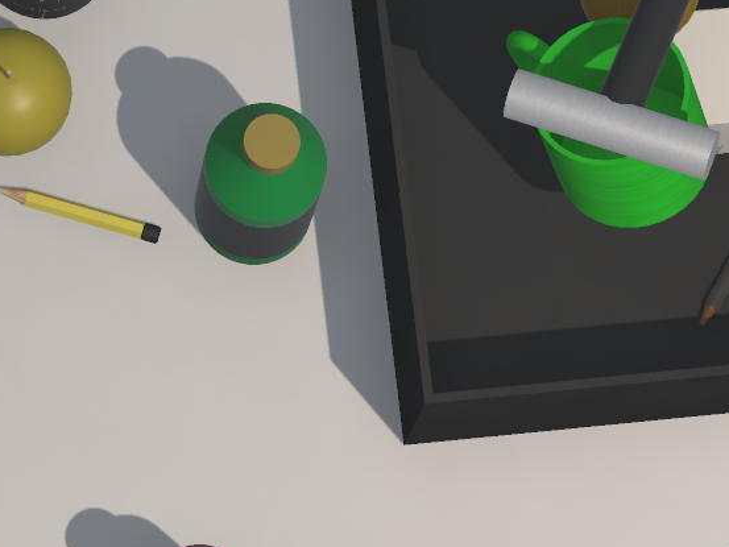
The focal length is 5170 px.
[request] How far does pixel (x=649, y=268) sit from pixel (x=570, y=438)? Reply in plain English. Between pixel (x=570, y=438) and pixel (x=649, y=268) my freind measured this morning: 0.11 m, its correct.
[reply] Measured in 3D, the distance from pixel (x=570, y=438) to pixel (x=649, y=268) is 0.11 m.
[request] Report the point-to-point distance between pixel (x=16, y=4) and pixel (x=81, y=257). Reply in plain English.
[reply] A string stretched from pixel (x=16, y=4) to pixel (x=81, y=257) would measure 0.15 m.
